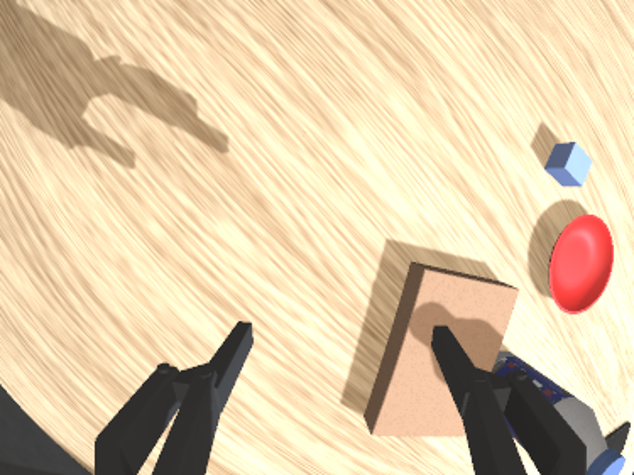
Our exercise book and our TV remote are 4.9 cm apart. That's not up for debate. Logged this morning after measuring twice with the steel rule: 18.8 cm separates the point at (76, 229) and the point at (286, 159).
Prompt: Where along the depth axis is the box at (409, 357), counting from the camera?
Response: 26.1 cm

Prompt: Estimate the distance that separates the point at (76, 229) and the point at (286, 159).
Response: 18.8 cm

